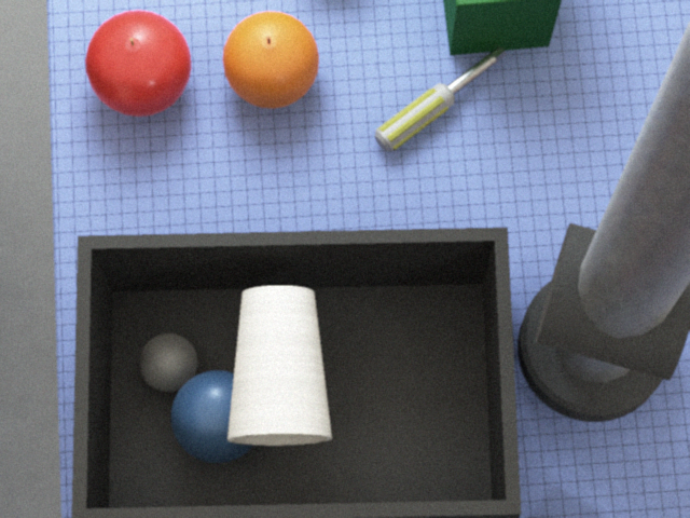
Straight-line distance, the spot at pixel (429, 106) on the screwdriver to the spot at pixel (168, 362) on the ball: 1 ft.
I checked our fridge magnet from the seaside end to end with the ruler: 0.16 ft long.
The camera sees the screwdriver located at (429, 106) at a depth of 5 ft.
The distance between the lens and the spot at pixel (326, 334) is 4 ft.
